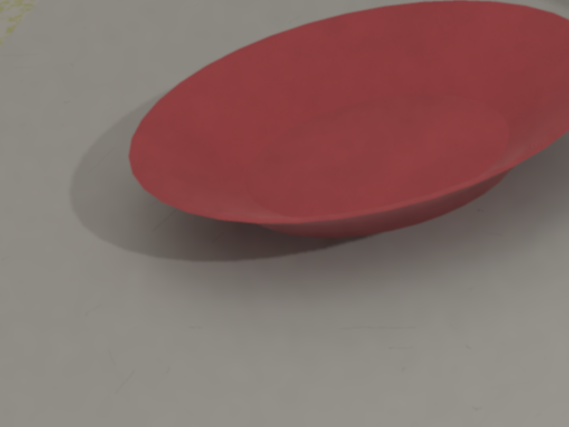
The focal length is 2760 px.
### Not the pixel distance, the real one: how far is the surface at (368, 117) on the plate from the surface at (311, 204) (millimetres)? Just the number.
56

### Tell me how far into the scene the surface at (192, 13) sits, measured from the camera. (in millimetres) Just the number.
978

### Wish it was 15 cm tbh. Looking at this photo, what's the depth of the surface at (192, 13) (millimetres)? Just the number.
978

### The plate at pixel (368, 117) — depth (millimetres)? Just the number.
859

